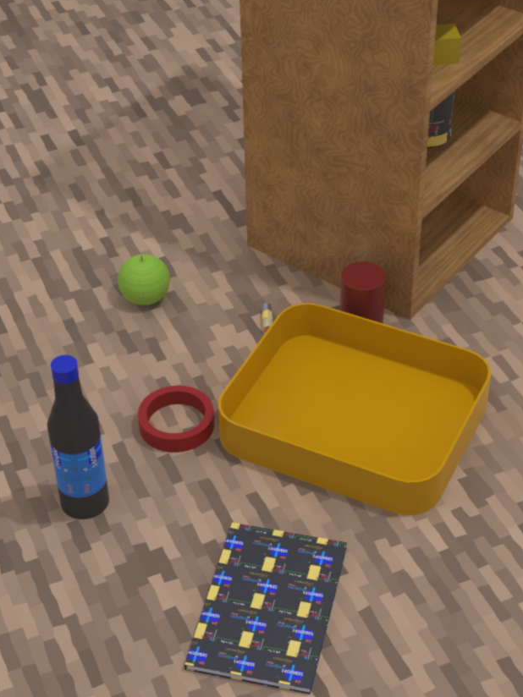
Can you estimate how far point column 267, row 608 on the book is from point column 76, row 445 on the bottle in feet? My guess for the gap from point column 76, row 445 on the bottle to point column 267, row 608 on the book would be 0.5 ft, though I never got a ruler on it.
About 0.9 ft, straight-line.

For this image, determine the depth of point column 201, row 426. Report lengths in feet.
It's 5.8 ft away.

